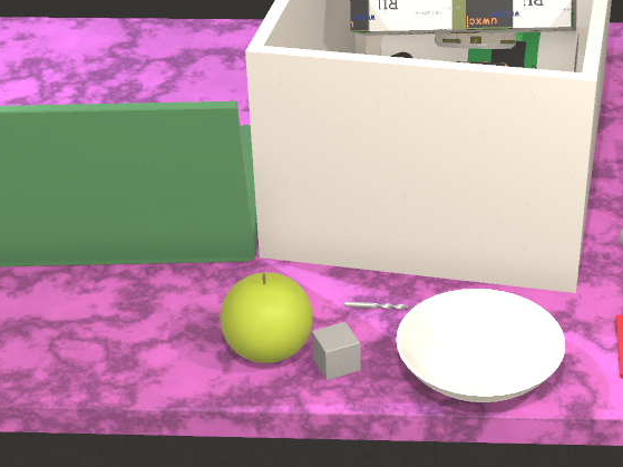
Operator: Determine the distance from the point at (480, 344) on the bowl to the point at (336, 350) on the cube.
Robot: 13.3 centimeters
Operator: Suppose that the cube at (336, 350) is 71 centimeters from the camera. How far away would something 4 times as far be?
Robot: 284 centimeters
